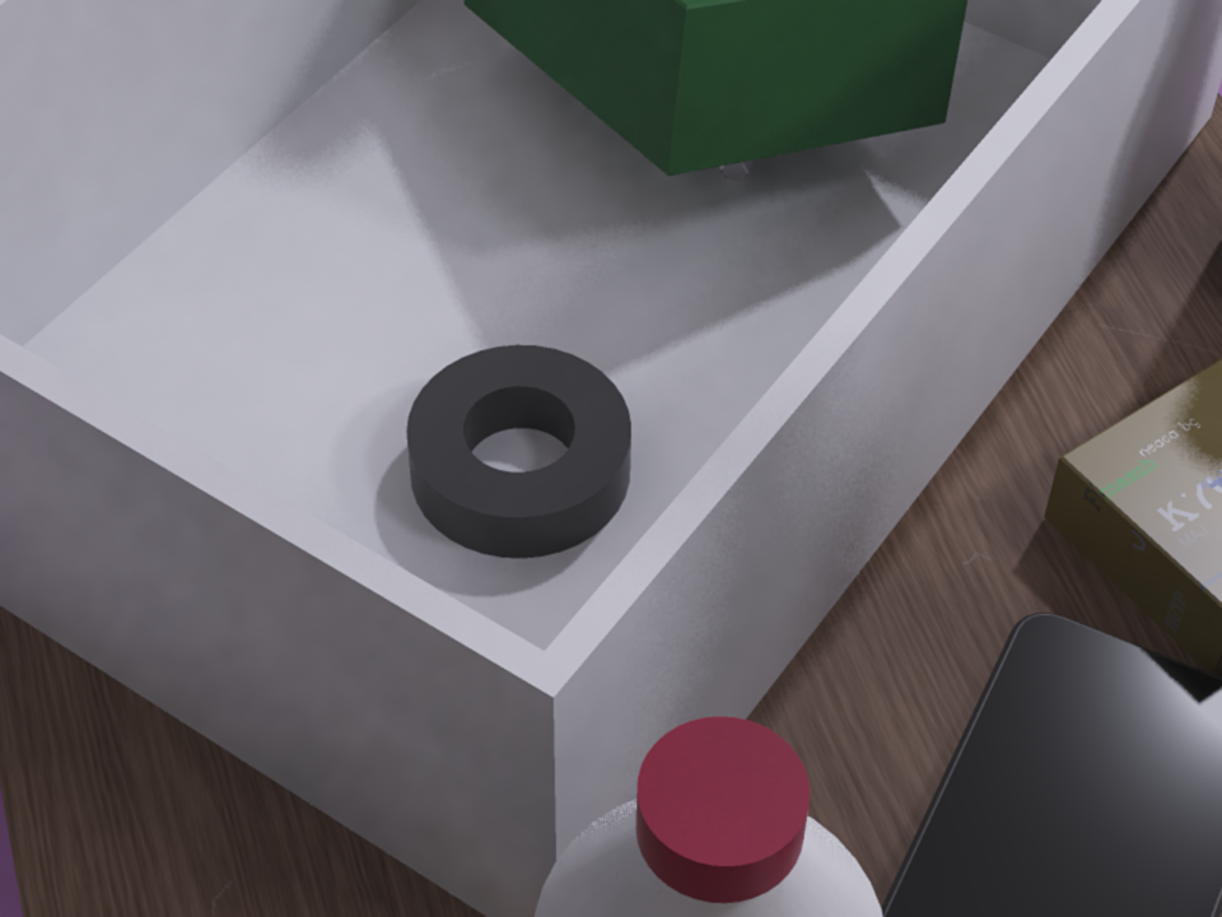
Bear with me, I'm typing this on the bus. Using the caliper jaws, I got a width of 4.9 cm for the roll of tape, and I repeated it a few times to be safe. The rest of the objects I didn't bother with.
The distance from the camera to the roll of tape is 50.1 cm.
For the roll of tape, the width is 4.9 cm.
